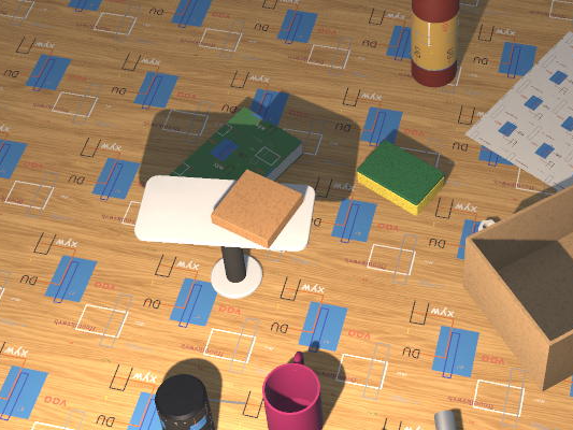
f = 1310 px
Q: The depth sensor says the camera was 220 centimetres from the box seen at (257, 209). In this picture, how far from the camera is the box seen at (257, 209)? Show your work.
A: Depth ≈ 220.0 cm, as given
Answer: 220.0 cm
